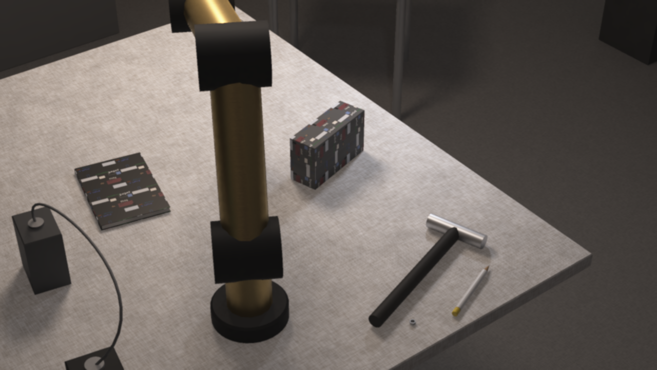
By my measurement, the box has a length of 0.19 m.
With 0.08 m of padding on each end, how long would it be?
0.35 m.
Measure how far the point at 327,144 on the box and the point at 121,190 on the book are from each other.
0.4 m.
